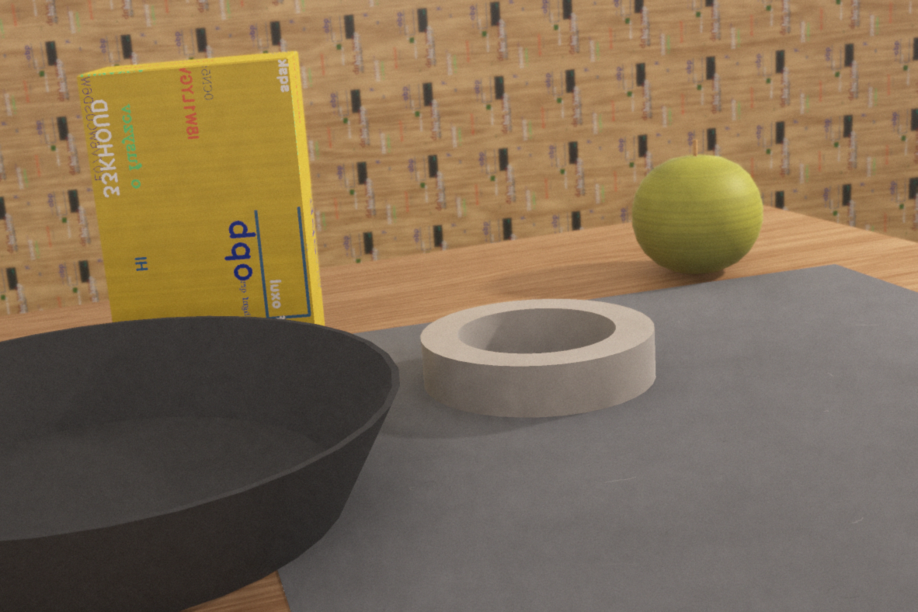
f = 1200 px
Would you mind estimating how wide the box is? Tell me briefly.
Around 10.6 centimetres across.
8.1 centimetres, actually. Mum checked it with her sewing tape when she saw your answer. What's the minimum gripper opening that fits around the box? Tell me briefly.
The stated value is 8.1 centimetres.
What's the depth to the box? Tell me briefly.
That's 44.6 centimetres.
